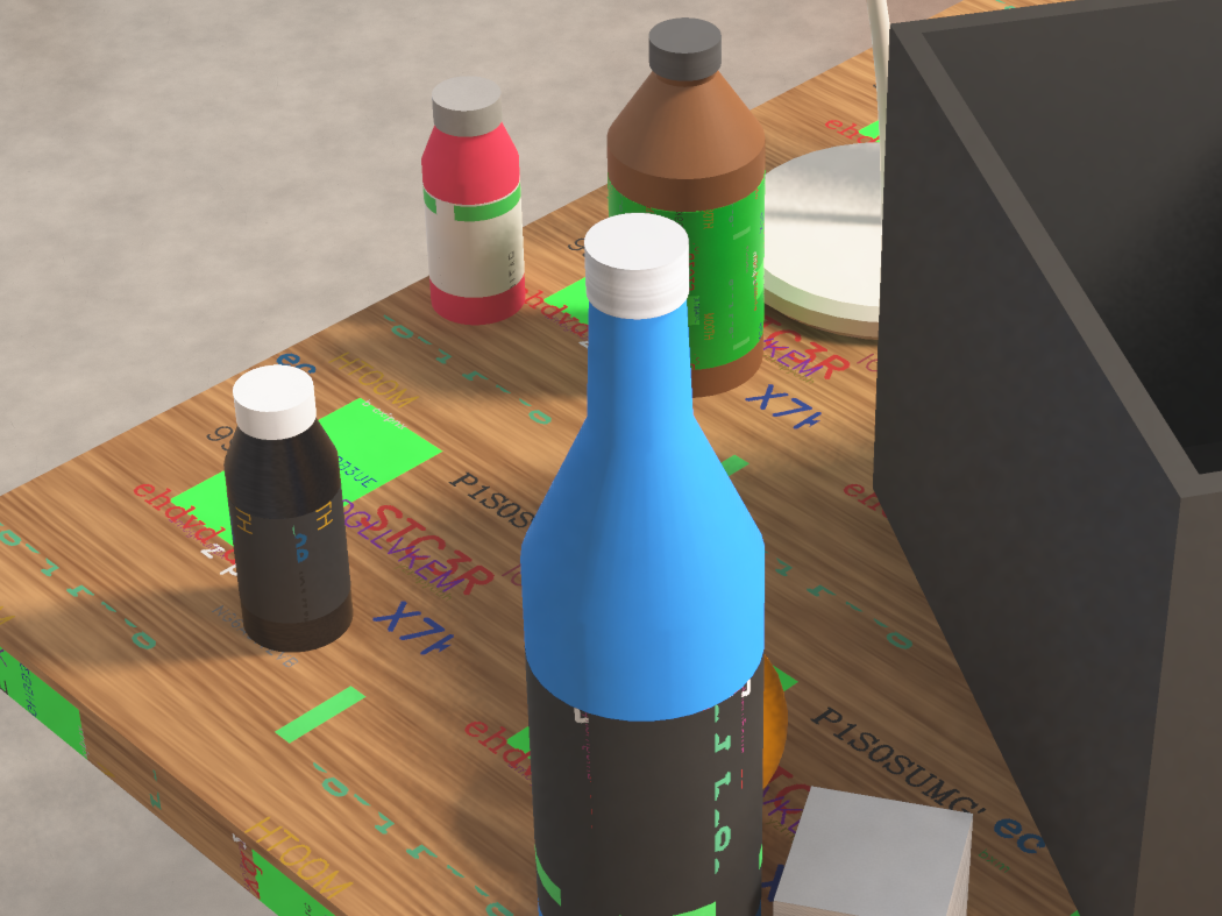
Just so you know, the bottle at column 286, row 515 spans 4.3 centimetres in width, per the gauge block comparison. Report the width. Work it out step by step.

Physical span = 4.3 cm (given)
Answer: 4.3 cm
